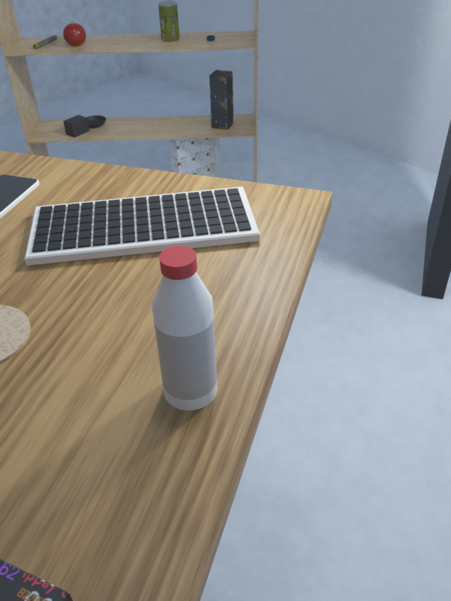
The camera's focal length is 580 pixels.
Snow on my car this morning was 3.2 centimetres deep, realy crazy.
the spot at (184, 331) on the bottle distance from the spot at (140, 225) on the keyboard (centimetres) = 32.5
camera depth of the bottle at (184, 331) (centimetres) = 48.5
